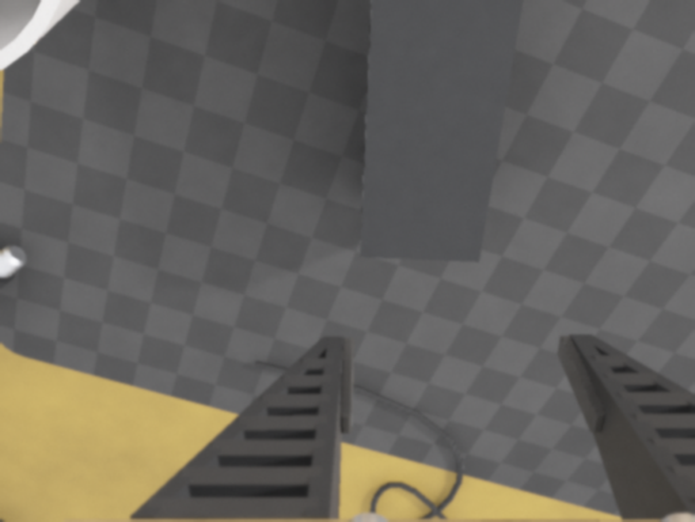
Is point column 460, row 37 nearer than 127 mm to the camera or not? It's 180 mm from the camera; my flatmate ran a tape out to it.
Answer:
no
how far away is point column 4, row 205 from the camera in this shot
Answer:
about 268 mm
